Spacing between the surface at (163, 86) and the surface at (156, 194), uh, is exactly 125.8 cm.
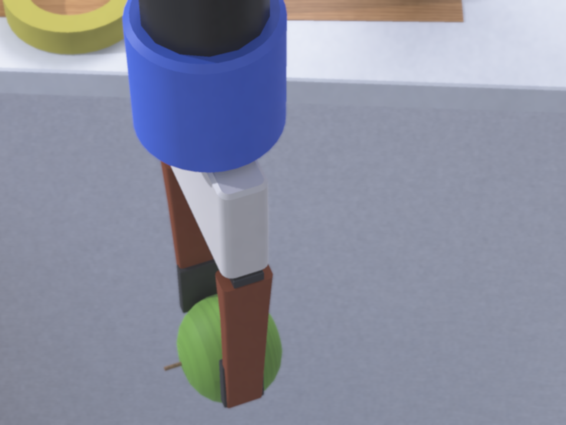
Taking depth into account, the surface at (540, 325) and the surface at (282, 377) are 28.5 cm apart.
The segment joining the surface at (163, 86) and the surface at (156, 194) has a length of 125.8 cm.
